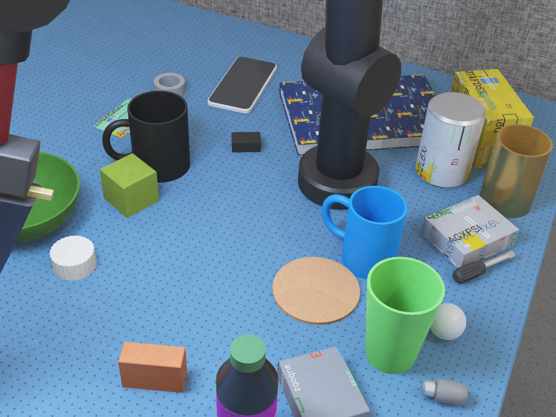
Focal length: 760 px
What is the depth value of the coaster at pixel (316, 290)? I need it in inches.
around 34.2 inches

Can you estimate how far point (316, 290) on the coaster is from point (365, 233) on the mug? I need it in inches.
around 3.5 inches

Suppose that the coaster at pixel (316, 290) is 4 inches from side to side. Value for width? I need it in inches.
4 inches

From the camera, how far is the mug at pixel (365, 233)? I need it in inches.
around 33.6 inches

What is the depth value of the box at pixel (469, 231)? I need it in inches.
around 36.5 inches

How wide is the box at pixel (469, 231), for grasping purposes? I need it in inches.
around 3.8 inches

